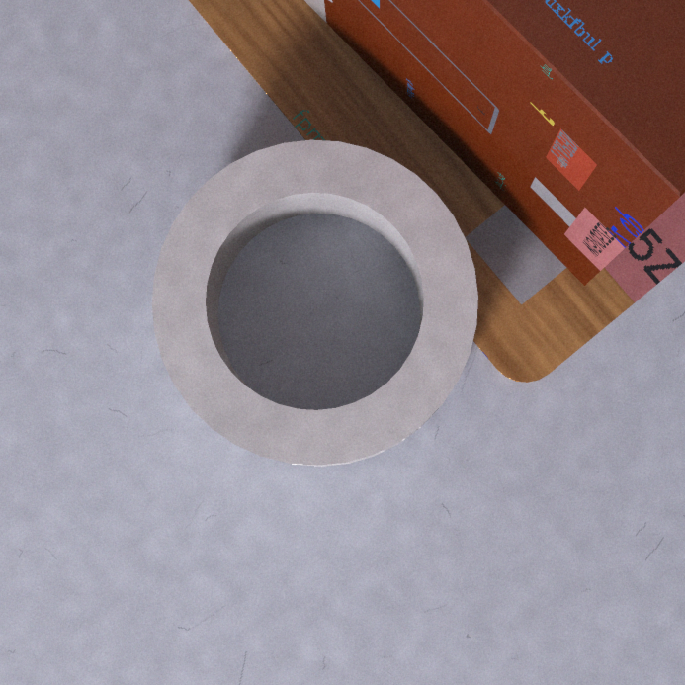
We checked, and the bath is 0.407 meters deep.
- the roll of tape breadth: 0.113 meters
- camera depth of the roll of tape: 0.604 meters
